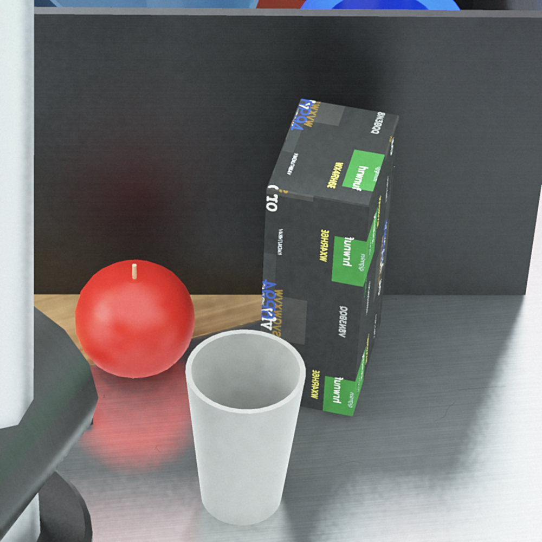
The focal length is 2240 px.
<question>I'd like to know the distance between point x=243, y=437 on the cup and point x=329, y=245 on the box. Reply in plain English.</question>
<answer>In the real scene, point x=243, y=437 on the cup and point x=329, y=245 on the box are separated by 13 cm, point to point.</answer>
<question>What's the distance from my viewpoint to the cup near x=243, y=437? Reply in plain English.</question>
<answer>Along the camera's viewing axis, the cup near x=243, y=437 is 124 cm out.</answer>
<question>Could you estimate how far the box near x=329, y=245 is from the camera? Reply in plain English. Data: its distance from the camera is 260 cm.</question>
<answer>The range from the camera to the box near x=329, y=245 is 260 cm.</answer>
